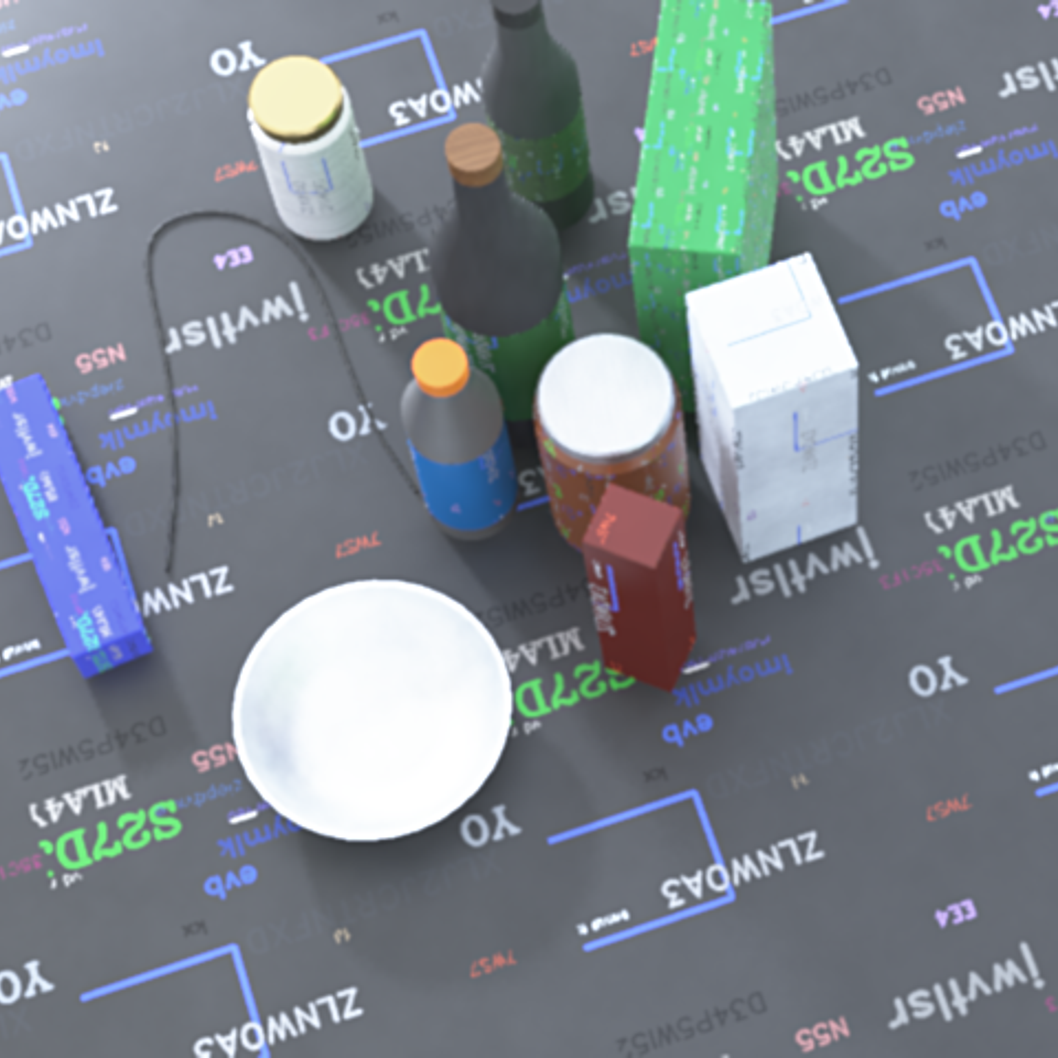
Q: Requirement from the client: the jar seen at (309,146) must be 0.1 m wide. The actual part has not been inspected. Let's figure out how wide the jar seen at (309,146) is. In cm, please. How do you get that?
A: Distance from the camera ≈ 199.6 cm
Edge pixels: (262, 162), (355, 133)
Apparent size = √((355 - 262)² + (162 - 133)²) = 97 px
Focal length ≈ 3250 px
Actual size = distance from the camera × apparent size / focal length = 199.6 × 97 / 3250 = 6.0 cm
